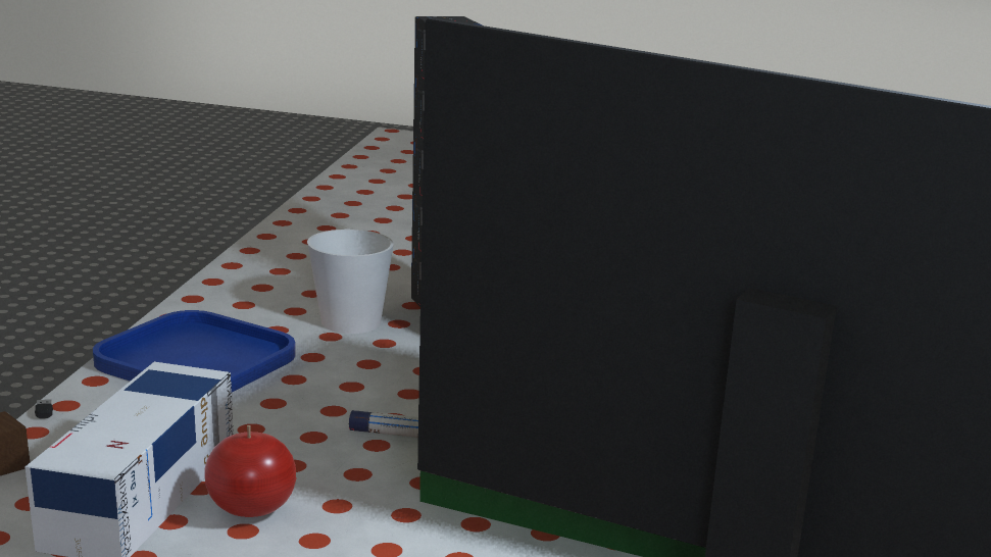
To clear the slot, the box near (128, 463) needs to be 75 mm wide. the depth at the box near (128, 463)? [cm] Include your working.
Actual span ≈ 9.6 cm
Edges: (92, 412), (172, 511)
Span in the image = √((172 - 92)² + (511 - 412)²) = 127 px
Focal length ≈ 1390 px
Depth = focal length · actual span / span in the image = 1390 · 9.6 / 127 = 105.1 cm
